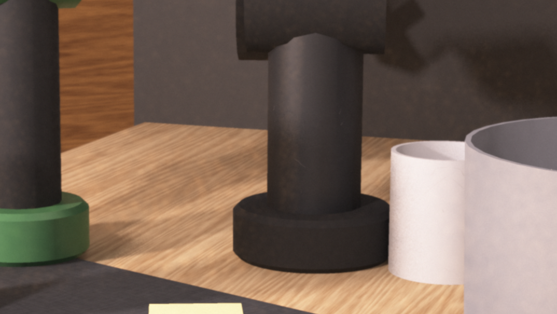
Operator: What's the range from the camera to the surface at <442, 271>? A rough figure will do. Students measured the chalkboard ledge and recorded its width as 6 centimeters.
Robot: ~98 centimeters
